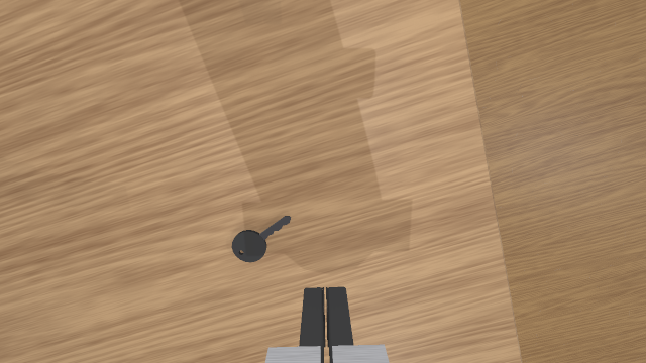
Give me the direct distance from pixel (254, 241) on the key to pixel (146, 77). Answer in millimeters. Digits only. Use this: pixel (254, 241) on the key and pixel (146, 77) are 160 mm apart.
160
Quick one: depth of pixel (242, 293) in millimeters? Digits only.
276
